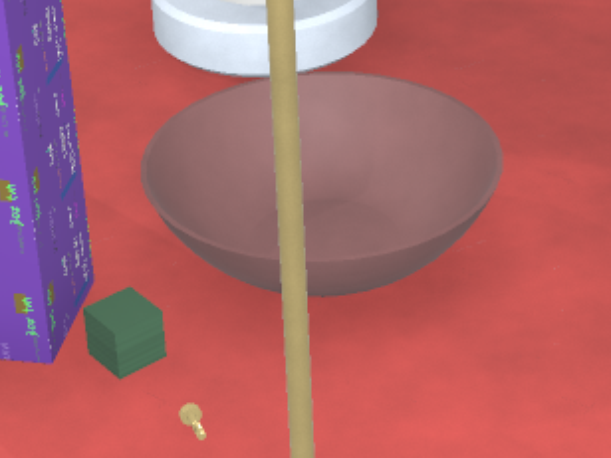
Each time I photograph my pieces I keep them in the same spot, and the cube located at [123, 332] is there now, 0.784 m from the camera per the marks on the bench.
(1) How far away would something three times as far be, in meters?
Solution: 2.352 m
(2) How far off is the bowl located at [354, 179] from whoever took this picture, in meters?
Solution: 0.904 m
